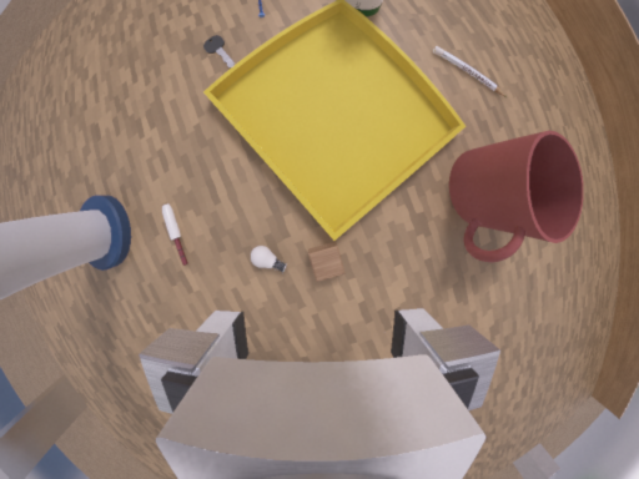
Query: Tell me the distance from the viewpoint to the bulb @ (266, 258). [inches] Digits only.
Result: 9.1
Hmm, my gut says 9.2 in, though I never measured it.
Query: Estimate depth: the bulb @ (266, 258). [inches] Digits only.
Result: 9.1
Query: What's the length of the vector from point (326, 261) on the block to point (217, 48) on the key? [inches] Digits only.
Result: 10.1
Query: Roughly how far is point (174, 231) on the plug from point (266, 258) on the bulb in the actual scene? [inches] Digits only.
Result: 4
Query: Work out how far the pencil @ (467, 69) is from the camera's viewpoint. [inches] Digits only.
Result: 8.4
